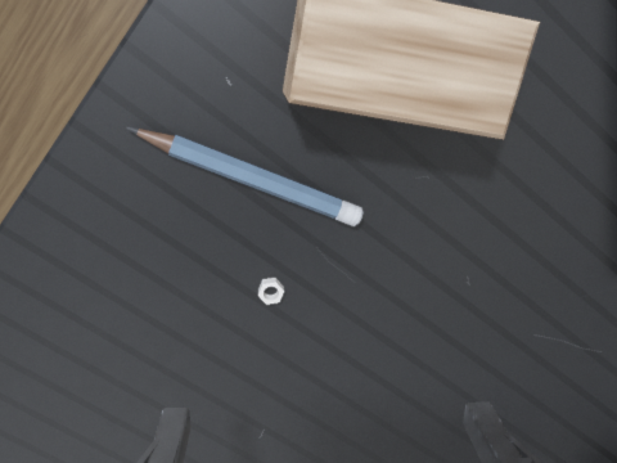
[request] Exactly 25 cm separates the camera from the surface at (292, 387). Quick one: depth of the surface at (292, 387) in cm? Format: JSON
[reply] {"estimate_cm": 25}
